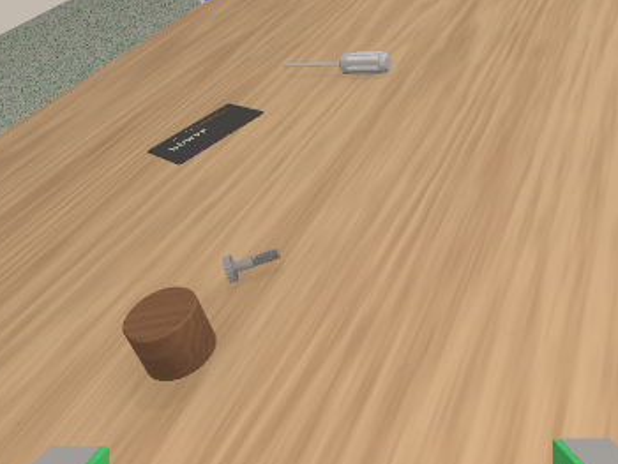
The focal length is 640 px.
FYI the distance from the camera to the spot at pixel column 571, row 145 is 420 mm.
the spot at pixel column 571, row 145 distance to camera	420 mm
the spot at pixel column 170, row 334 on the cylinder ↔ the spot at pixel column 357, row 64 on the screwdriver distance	370 mm
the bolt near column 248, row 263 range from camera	399 mm
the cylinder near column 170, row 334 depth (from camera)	333 mm
